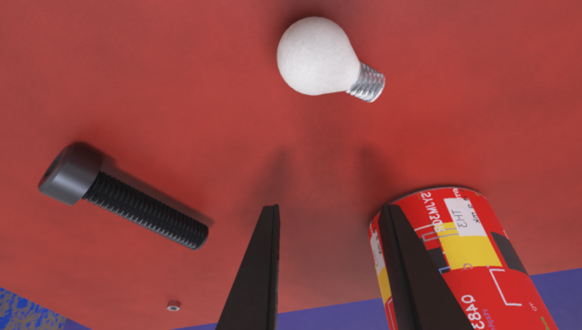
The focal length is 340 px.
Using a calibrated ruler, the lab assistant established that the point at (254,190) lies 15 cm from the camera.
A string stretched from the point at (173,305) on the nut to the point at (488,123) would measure 21 cm.
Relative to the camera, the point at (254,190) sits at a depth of 15 cm.
